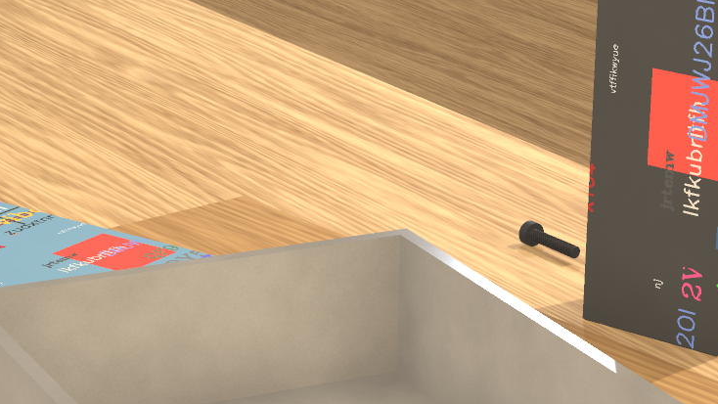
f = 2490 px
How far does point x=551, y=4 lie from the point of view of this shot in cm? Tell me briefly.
That's 422.2 centimeters.
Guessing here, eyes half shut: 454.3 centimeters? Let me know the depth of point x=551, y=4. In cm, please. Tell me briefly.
Approximately 422.2 centimeters.
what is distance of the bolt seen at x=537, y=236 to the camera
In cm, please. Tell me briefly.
116.7 centimeters from the camera.
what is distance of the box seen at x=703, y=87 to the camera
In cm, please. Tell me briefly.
Its depth is about 101.5 centimeters.
